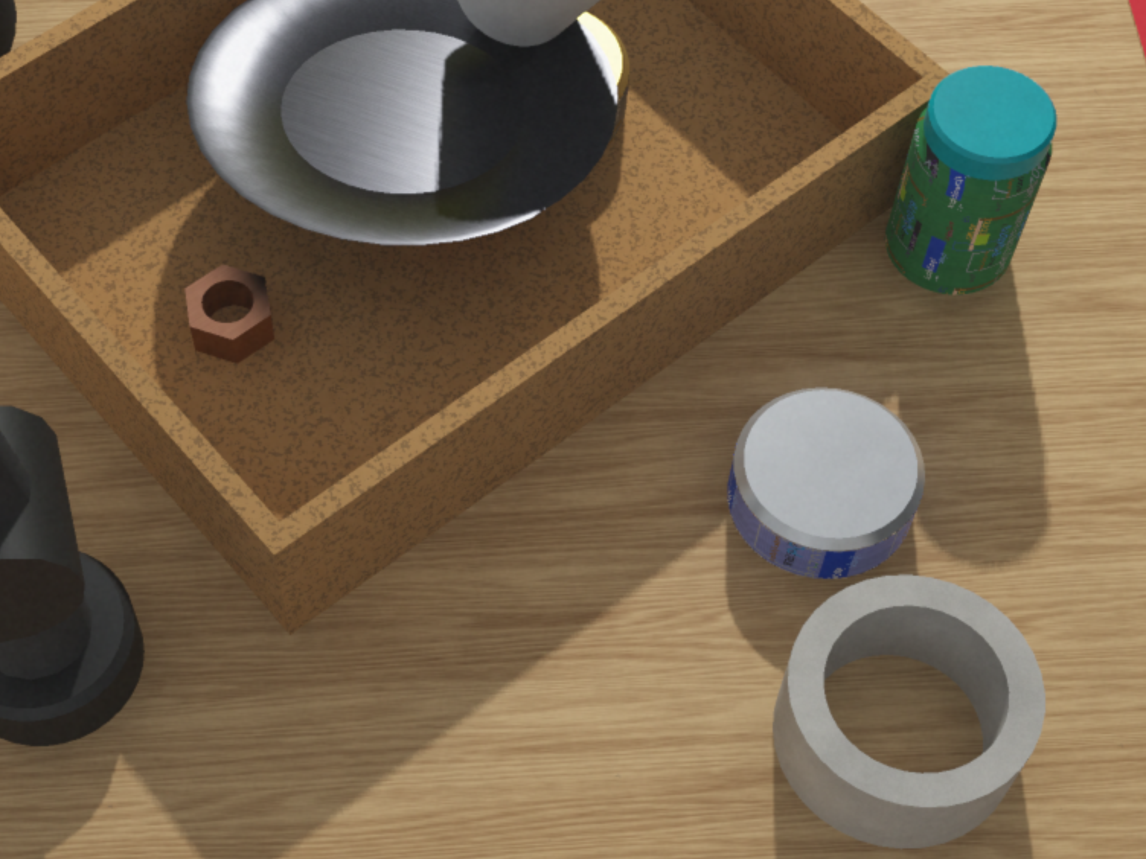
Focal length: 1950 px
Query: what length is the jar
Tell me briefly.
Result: It comes to about 109 mm.
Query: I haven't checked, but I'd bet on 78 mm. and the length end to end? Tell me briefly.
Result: around 109 mm
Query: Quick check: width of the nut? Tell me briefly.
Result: I'd say 38 mm.
